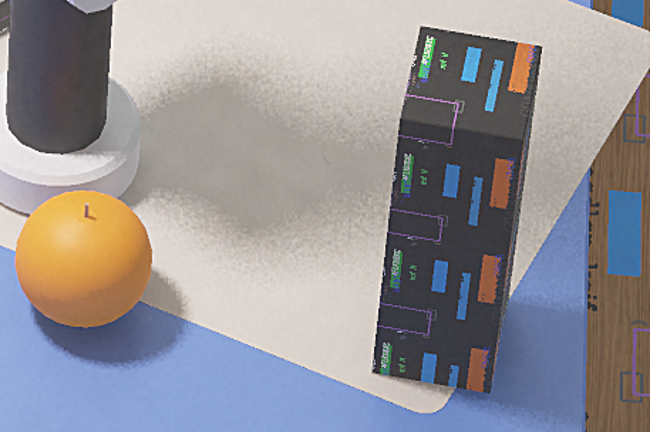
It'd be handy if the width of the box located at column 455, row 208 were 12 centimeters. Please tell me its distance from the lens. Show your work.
Actual size ≈ 7.0 cm
Opposite edges: (391, 201), (518, 218)
Apparent size = √((518 − 391)² + (218 − 201)²) = 128 px
Focal length ≈ 6050 px
Distance = focal length × actual size ÷ apparent size = 6050 × 7.0 ÷ 128 = 330.9 cm
